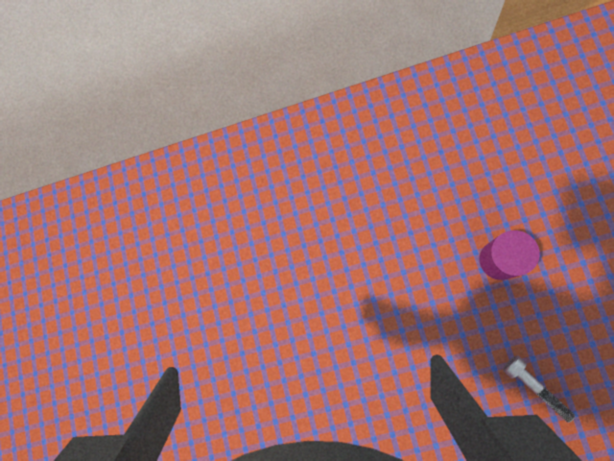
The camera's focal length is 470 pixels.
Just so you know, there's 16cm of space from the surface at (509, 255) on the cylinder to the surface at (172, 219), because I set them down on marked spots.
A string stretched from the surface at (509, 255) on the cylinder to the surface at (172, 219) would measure 16cm.
